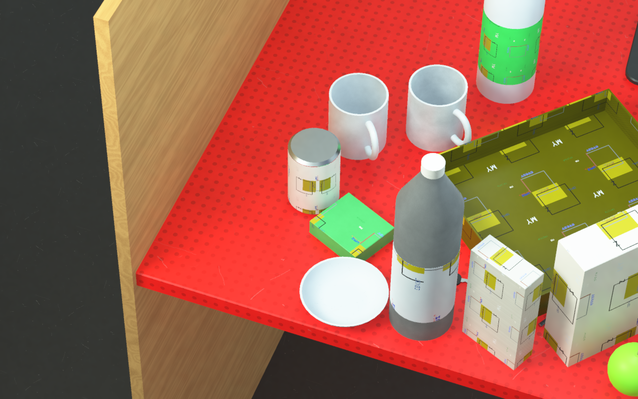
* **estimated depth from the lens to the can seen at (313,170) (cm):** 275
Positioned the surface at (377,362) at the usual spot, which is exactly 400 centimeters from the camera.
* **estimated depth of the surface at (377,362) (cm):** 400
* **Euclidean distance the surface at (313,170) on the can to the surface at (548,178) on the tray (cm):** 39
